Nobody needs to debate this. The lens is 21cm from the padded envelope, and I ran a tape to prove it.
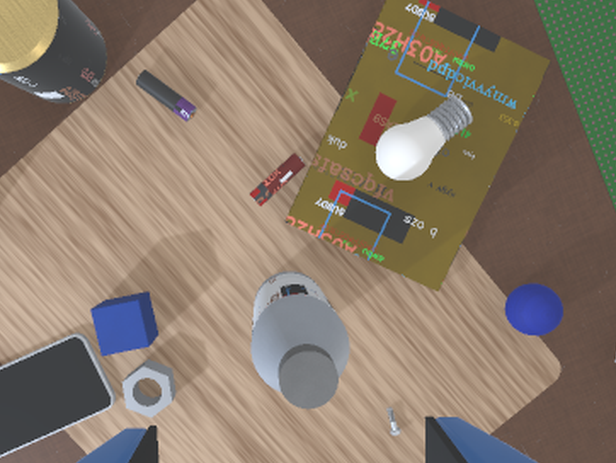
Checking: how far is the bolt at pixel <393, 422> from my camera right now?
Roughly 45.2cm.
